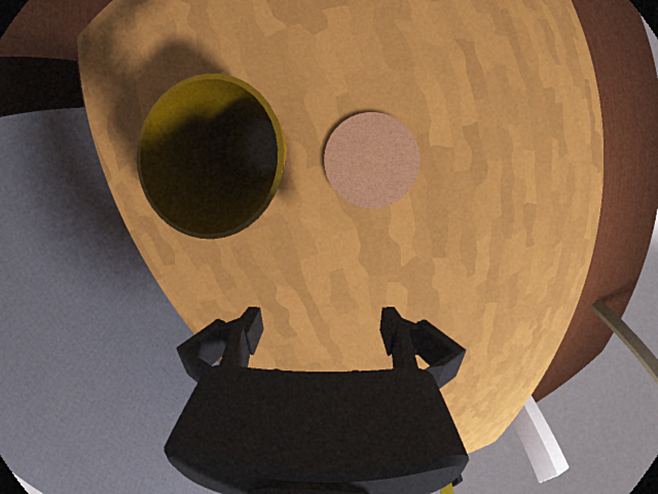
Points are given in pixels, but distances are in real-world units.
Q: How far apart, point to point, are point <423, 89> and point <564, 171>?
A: 24.8 centimetres
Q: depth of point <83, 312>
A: 25.7 centimetres
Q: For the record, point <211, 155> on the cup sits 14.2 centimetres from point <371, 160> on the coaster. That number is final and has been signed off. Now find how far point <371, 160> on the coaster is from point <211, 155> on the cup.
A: 14.2 centimetres
